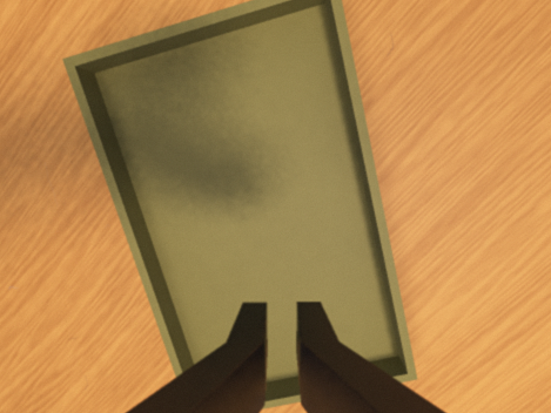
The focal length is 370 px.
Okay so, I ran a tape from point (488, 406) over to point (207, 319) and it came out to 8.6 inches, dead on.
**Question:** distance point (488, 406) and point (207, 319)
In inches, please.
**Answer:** Using the given value, 8.6 inches.

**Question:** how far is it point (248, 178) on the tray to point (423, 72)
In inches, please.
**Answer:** It comes to 5 inches.

